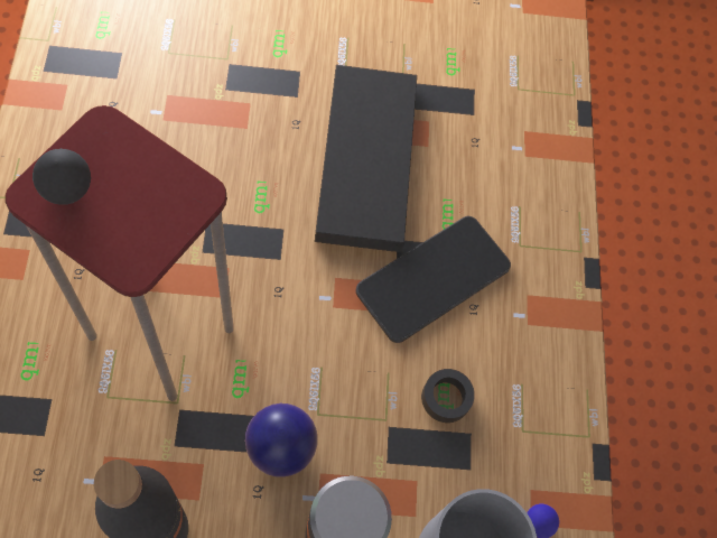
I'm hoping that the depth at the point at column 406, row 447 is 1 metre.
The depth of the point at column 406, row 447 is 0.879 metres.
